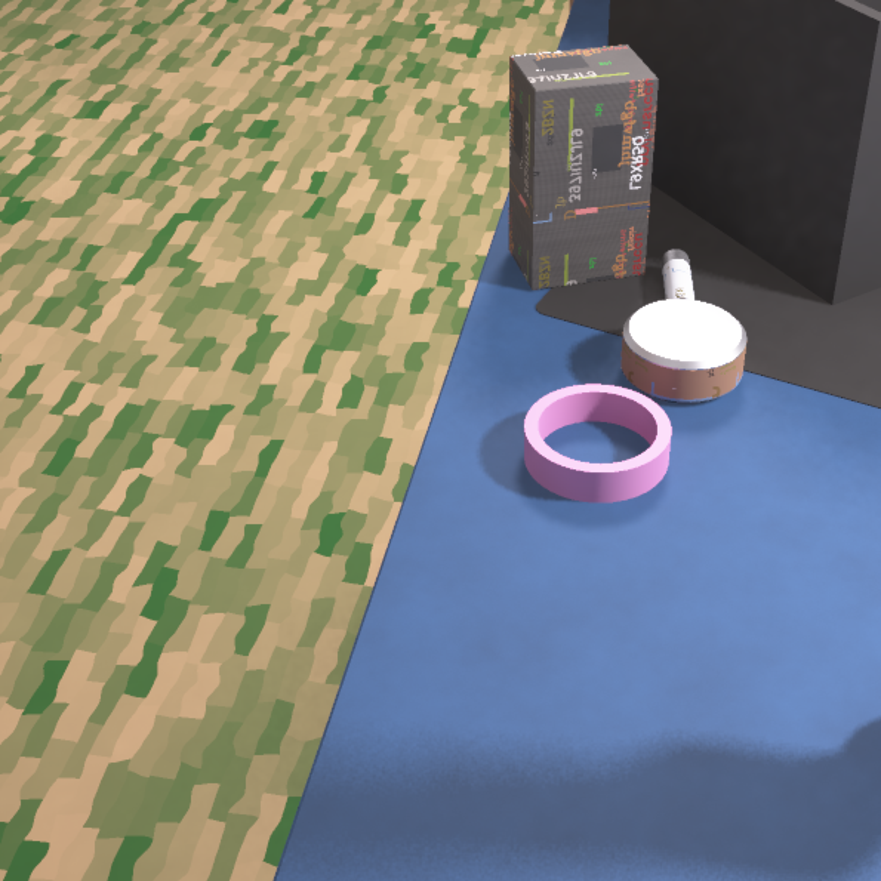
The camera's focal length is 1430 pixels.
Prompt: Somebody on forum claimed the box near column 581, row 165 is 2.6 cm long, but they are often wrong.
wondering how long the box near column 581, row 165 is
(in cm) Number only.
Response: 17

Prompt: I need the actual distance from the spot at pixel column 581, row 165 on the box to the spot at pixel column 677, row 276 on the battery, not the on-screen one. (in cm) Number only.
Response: 11

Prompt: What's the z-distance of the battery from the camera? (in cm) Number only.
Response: 105.9

